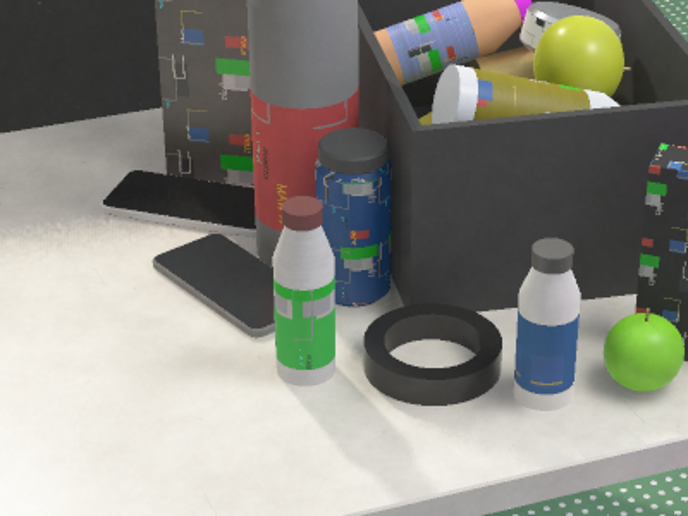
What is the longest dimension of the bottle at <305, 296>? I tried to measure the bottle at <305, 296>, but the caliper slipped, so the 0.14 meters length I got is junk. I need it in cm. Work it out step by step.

Distance from the camera ≈ 139.1 cm
Edges: (304, 196), (304, 386)
Size in the image = 386 - 196 = 190 px
Focal length ≈ 1850 px
Actual size = distance from the camera × size in the image / focal length = 139.1 × 190 / 1850 = 14.3 cm
